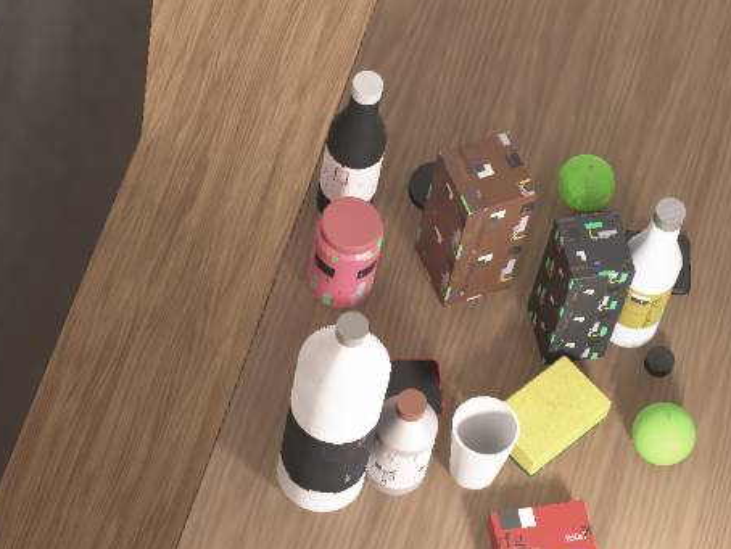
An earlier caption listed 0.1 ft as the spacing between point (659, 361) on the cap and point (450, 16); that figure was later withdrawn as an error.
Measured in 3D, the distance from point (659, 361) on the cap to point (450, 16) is 1.6 ft.
